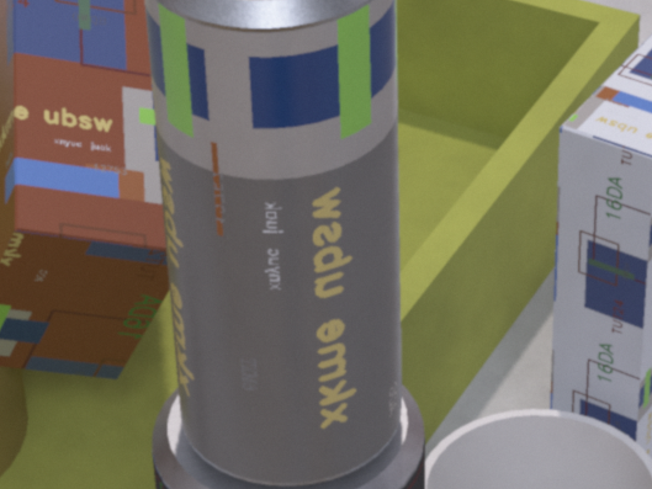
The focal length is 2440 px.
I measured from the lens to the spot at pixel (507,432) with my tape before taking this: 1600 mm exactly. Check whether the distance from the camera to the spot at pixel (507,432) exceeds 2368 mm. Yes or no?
No

